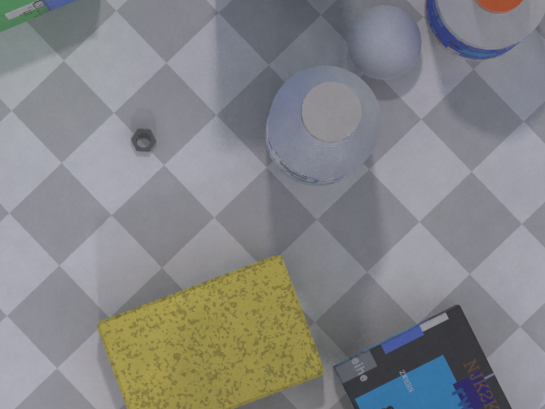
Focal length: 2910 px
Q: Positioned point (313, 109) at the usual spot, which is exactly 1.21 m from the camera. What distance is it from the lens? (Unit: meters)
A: 1.21 m
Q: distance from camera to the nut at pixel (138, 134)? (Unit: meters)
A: about 1.39 m
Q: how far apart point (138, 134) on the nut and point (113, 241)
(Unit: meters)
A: about 0.05 m
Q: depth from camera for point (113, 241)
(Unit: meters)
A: about 1.4 m
